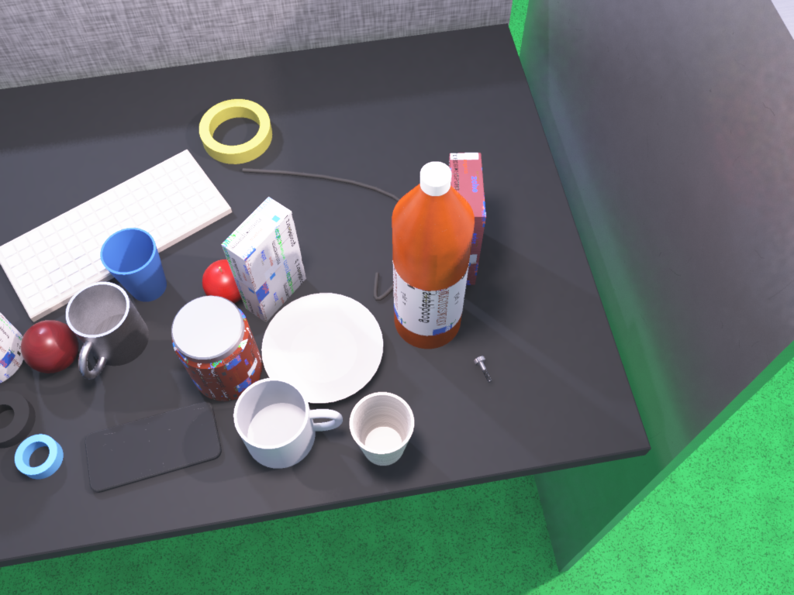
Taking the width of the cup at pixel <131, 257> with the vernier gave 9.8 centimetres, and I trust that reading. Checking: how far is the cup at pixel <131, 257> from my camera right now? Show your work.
True size ~ 9.8 cm (your figure)
Edge pixels: (111, 234), (165, 288)
Size in the image = sqrt((165 - 111)**2 + (288 - 234)**2) = 76 px
Focal length ~ 790 px
Depth = focal length * true size / size in the image = 790 * 9.8 / 76 = 101.9 cm
